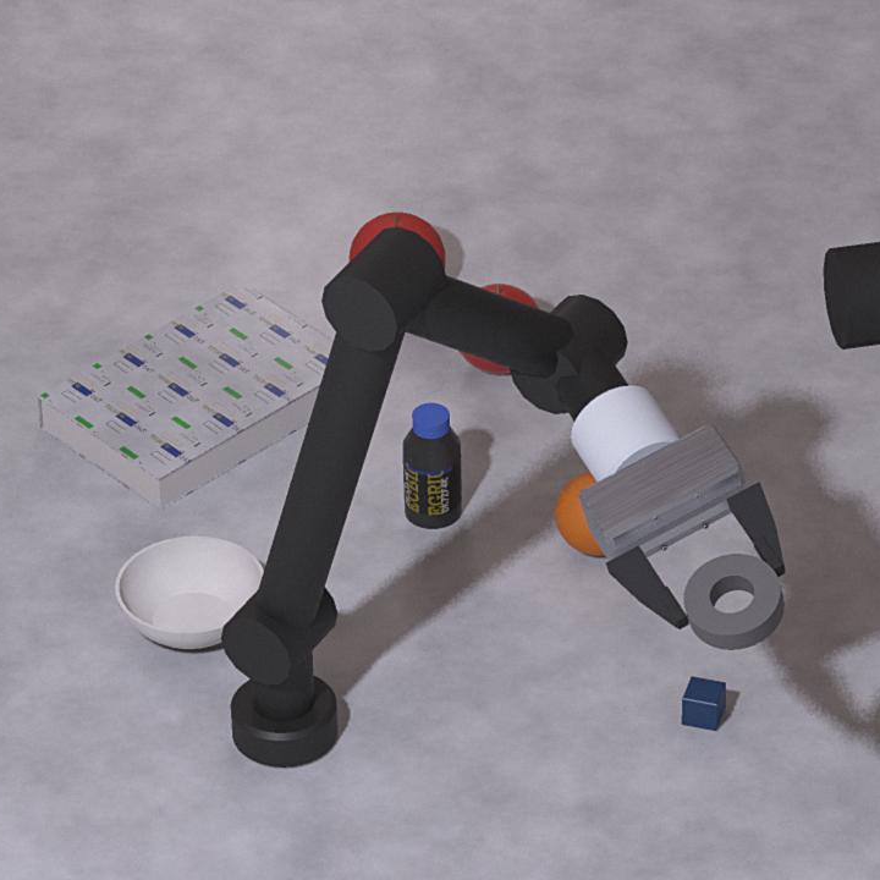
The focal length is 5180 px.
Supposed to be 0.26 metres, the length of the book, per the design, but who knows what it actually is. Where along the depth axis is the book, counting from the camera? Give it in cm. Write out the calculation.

Real size ≈ 22.9 cm
Edges: (87, 460), (316, 331)
Size in pixels = √((316 − 87)² + (460 − 331)²) = 263 px
Depth = focal length × real size / size in pixels = 5180 × 22.9 / 263 = 451.0 cm
